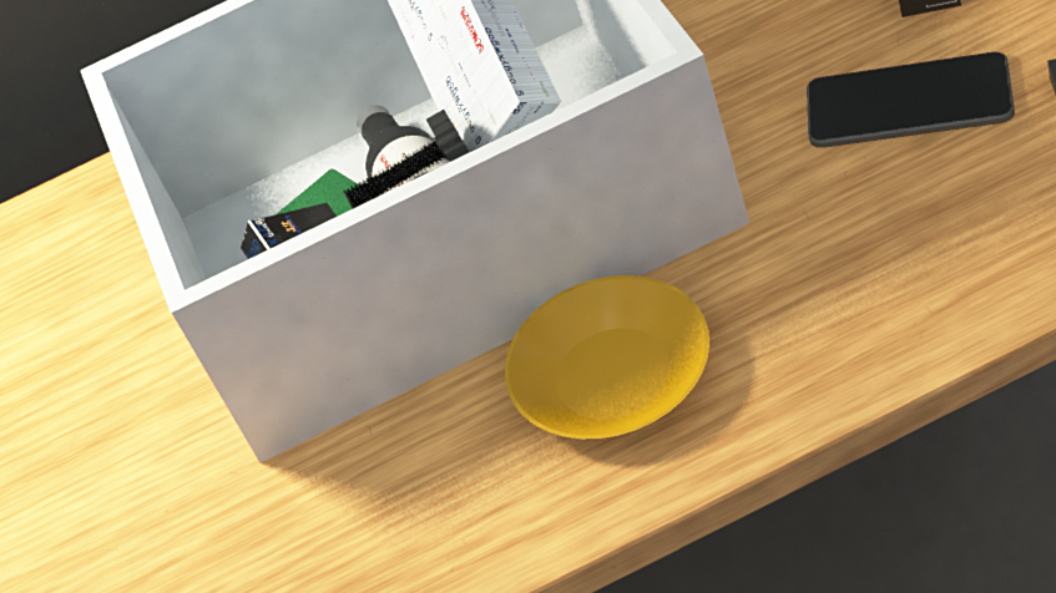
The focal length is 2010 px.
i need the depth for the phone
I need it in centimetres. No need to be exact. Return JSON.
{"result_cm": 151}

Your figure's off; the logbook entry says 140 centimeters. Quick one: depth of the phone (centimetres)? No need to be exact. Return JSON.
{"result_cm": 140}

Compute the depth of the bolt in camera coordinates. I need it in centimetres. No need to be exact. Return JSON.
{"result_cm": 134}

